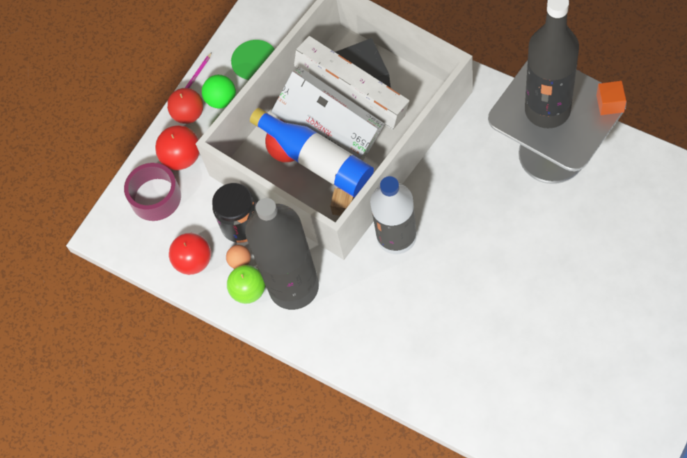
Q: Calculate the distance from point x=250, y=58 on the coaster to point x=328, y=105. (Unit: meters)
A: 0.28 meters.
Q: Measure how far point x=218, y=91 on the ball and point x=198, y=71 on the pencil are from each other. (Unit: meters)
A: 0.1 meters.
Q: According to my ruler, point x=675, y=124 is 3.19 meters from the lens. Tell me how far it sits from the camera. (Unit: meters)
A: 3.19 meters.
